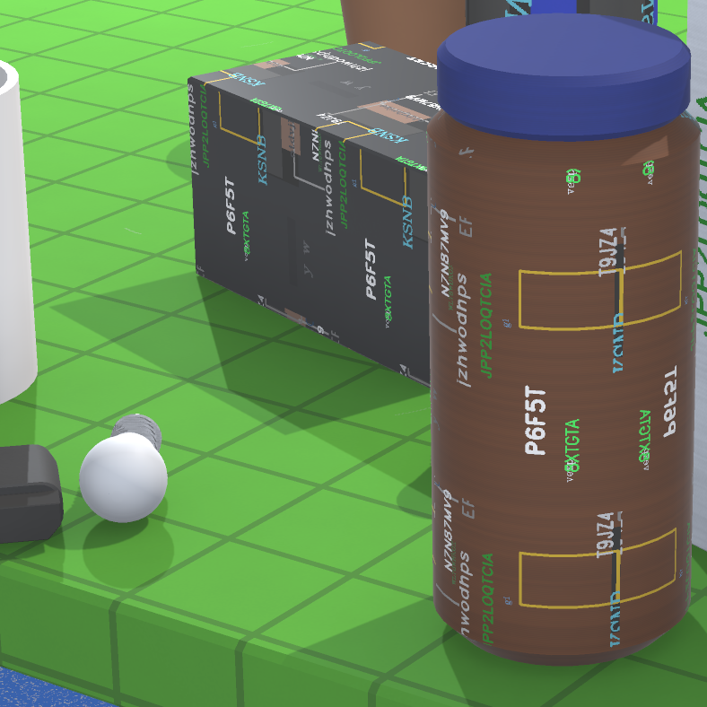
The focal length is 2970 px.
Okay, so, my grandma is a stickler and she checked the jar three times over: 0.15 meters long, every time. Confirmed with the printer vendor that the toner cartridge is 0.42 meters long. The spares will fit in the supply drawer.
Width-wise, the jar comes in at 0.06 meters.
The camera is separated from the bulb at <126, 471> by 0.75 meters.
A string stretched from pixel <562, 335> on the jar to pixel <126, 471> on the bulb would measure 0.15 meters.
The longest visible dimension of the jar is 0.15 meters.
